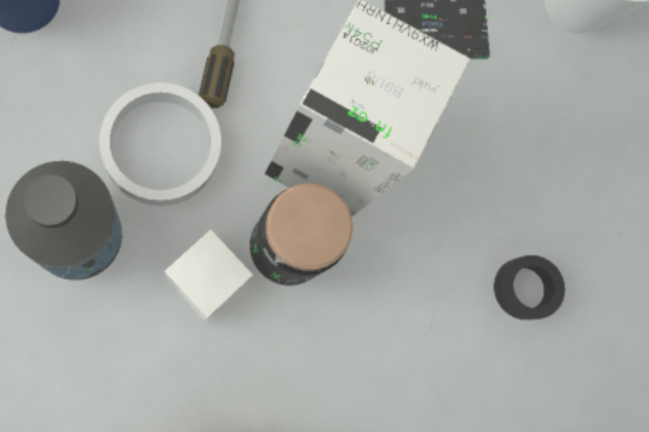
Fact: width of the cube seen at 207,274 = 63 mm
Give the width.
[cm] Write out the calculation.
True size = 6.3 cm (your figure)
There's nothing to calculate: the width is 6.3 cm.
